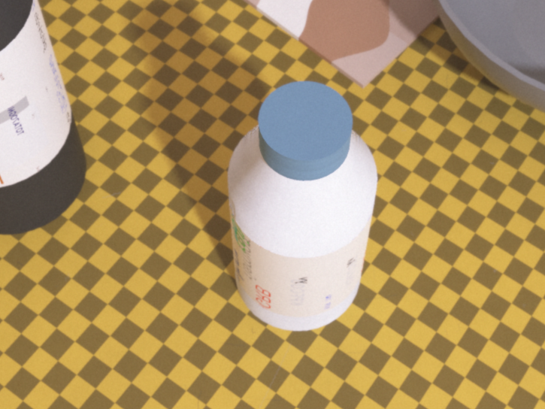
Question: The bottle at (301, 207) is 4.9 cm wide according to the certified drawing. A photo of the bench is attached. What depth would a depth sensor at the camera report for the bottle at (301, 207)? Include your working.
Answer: Physical size ≈ 4.9 cm (your figure)
Edges: (229, 206), (373, 206)
Size in pixels = 373 - 229 = 144 px
Focal length ≈ 1010 px
Depth = focal length · physical size / size in pixels = 1010 · 4.9 / 144 = 34.4 cm
